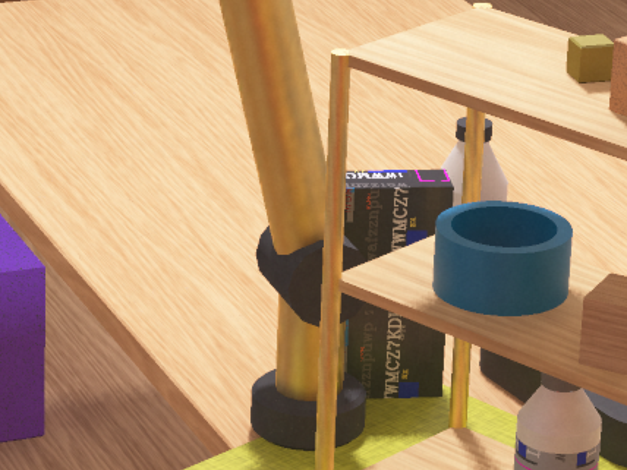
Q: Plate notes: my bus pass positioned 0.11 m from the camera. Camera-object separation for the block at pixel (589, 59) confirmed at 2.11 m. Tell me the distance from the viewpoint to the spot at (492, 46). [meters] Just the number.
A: 2.18
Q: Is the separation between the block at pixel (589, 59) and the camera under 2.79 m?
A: yes
